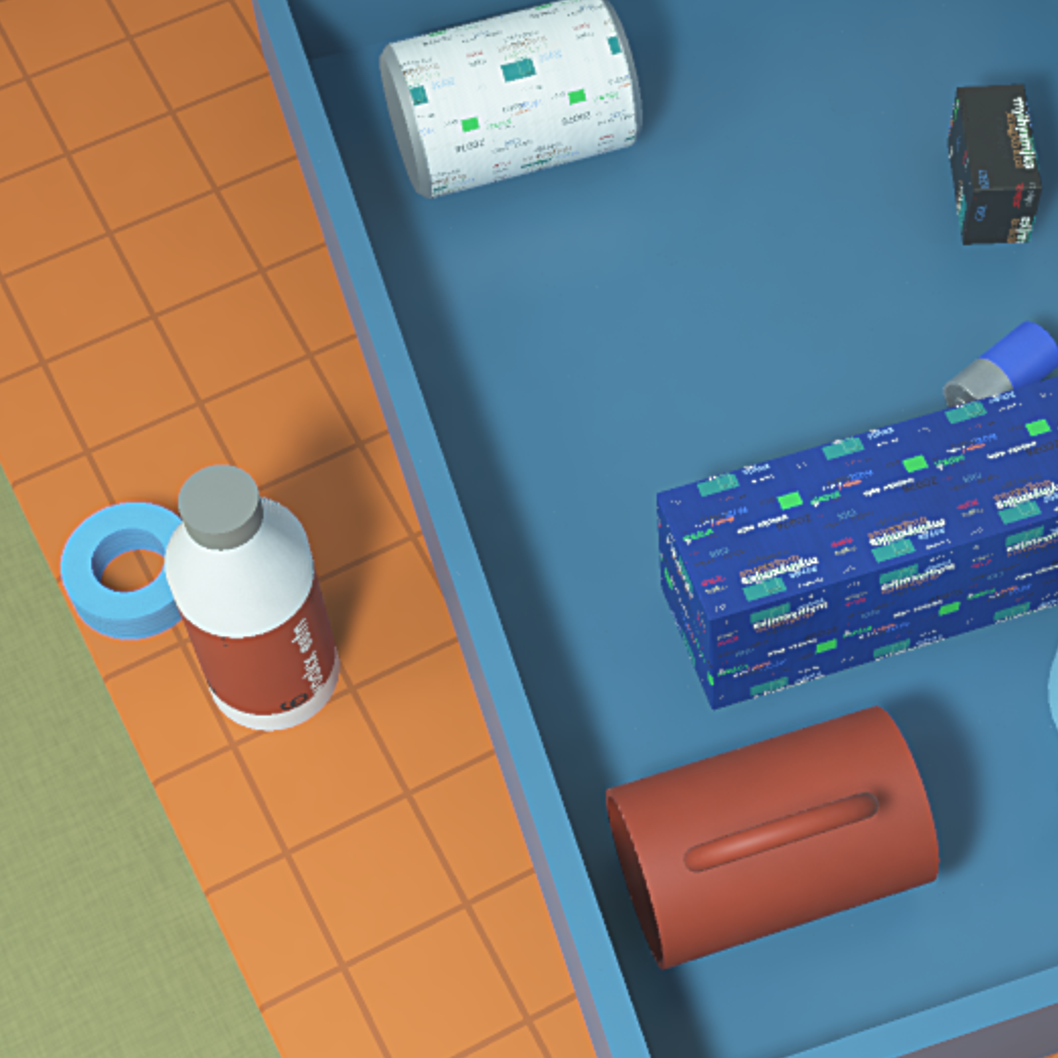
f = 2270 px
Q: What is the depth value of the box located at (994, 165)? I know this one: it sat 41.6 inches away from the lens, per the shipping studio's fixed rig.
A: 41.6 inches.
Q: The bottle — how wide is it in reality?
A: 2.2 inches.
